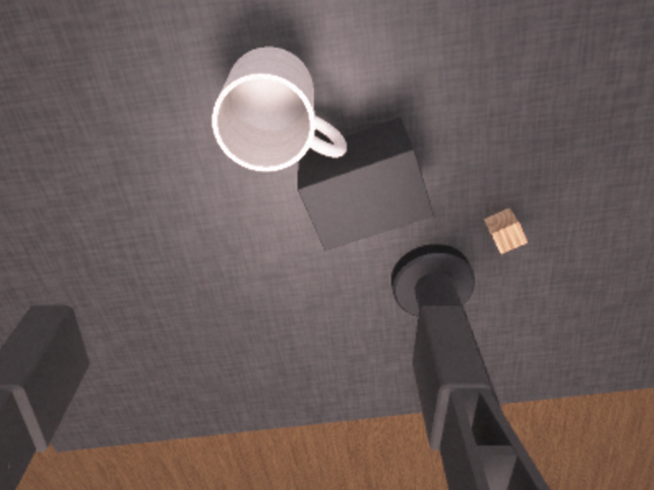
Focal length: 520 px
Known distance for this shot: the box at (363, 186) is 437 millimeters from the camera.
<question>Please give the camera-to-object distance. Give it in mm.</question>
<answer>437</answer>
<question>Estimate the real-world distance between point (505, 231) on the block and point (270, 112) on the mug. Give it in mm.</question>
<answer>259</answer>
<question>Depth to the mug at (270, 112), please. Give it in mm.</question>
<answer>472</answer>
